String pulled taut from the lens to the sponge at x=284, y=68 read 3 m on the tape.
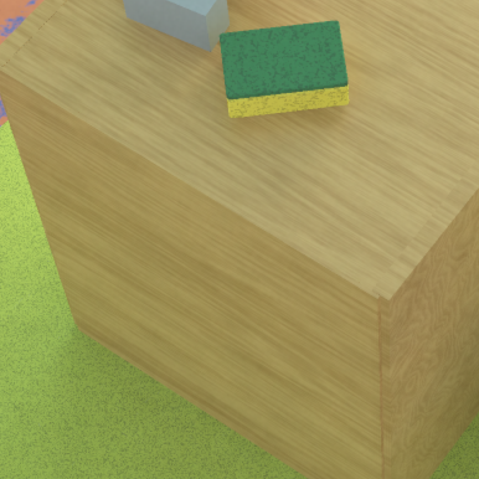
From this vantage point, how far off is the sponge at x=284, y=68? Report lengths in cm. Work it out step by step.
Depth ≈ 300.0 cm, as given
So the depth is 300.0 cm.
